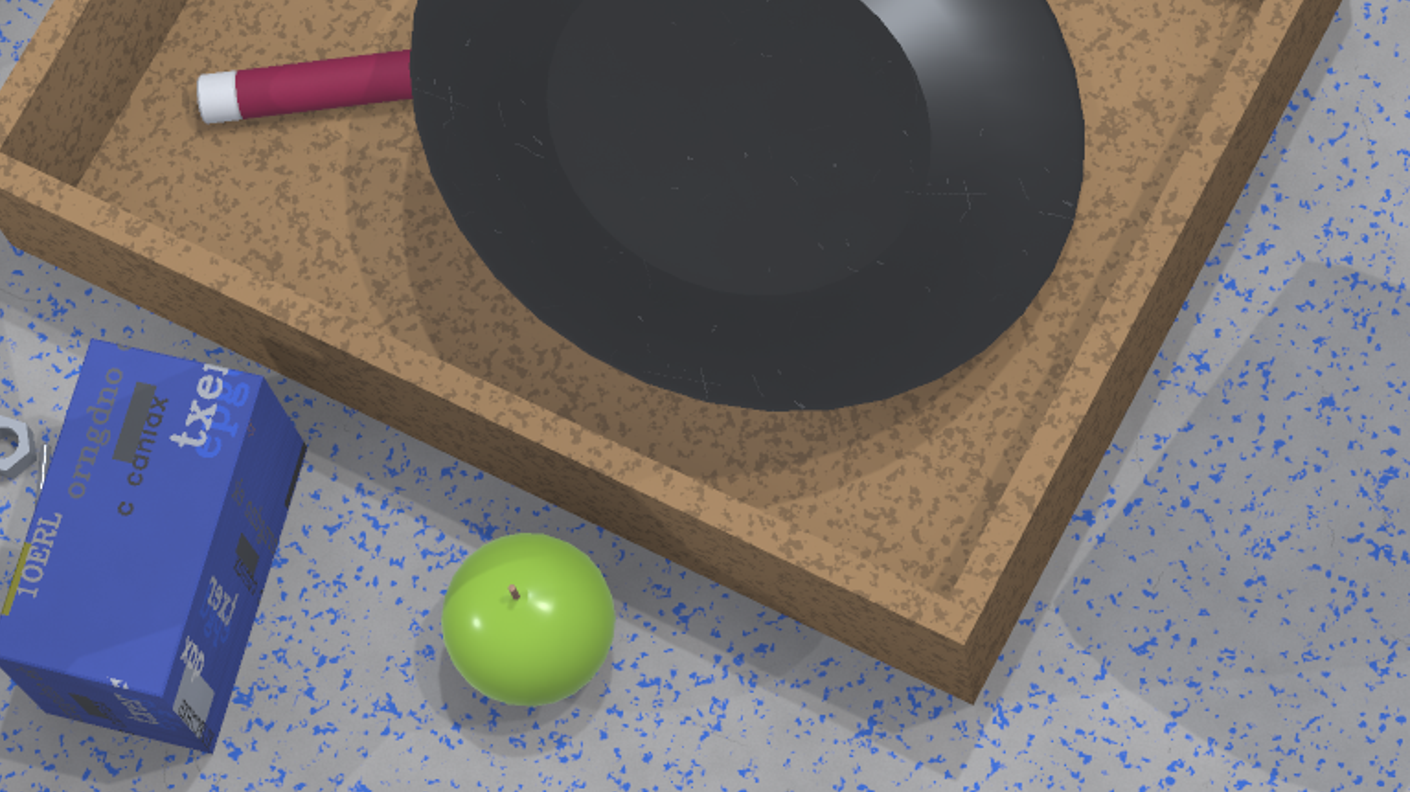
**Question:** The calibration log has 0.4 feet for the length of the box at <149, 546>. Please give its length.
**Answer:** 0.4 feet

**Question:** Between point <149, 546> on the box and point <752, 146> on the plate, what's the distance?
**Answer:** Approximately 0.8 feet

